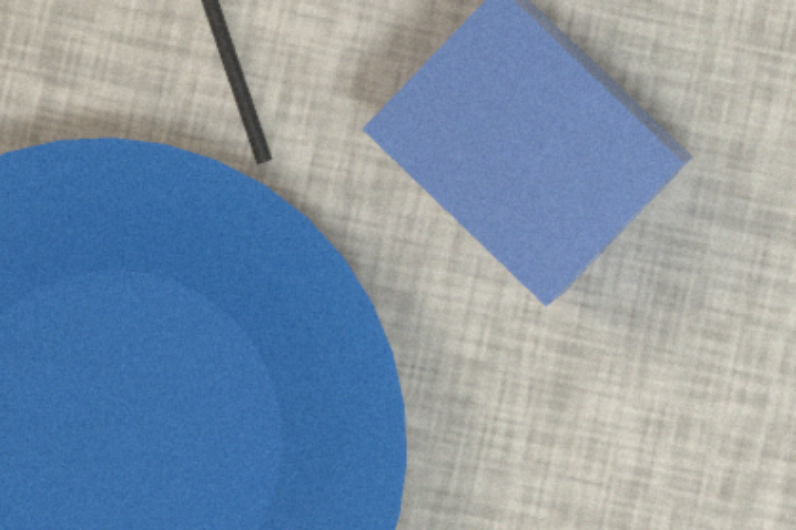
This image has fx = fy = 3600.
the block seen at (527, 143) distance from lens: 80.3 cm
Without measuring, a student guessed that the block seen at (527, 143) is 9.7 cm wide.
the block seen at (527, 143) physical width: 5.8 cm
